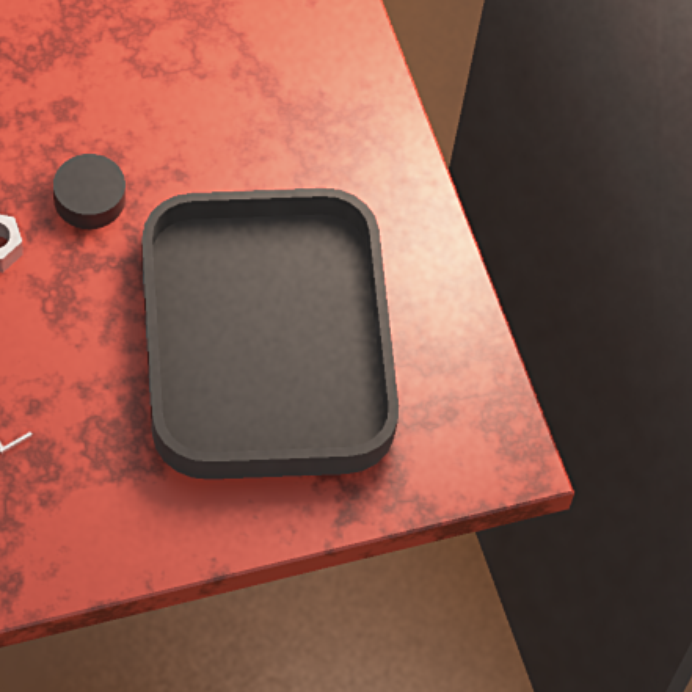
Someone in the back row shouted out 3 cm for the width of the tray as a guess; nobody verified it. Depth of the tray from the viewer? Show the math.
Physical size ≈ 18.3 cm
Endpoints: (146, 340), (389, 326)
Apparent size = √((389 − 146)² + (340 − 326)²) = 243 px
Focal length ≈ 2540 px
Depth = focal length × physical size ÷ apparent size = 2540 × 18.3 ÷ 243 = 191.3 cm
